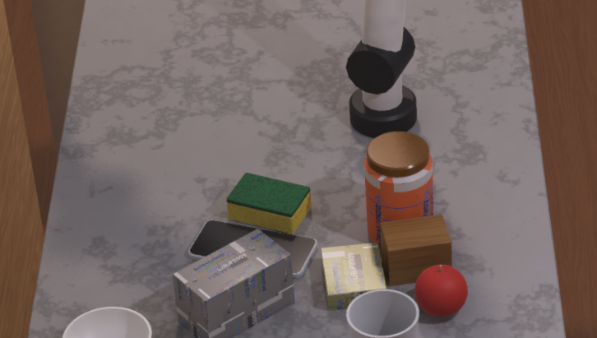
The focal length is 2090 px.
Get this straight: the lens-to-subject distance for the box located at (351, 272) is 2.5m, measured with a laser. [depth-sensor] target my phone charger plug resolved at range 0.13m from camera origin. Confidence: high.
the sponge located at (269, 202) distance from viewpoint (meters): 2.6
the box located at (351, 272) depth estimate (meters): 2.5
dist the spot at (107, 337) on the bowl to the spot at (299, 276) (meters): 0.25
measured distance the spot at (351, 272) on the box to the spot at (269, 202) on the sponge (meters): 0.17
